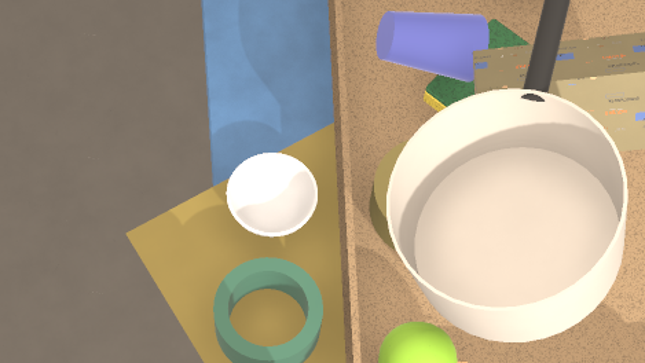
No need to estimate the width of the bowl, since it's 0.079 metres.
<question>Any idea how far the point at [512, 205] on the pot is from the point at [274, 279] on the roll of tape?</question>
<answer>0.208 metres</answer>
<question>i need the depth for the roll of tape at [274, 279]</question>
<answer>0.992 metres</answer>
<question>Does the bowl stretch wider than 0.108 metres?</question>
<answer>nope</answer>
